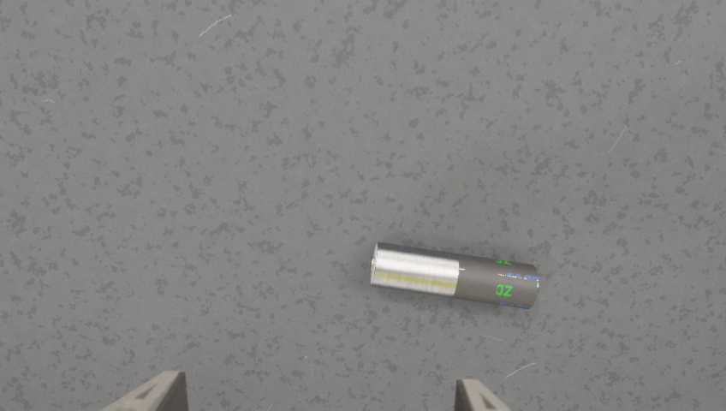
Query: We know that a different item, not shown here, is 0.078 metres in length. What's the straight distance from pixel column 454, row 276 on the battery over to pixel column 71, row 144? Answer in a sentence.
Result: The Euclidean distance from pixel column 454, row 276 on the battery to pixel column 71, row 144 measures 0.163 metres.
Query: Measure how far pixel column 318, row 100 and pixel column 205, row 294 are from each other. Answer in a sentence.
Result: From pixel column 318, row 100 to pixel column 205, row 294 it is 0.098 metres.
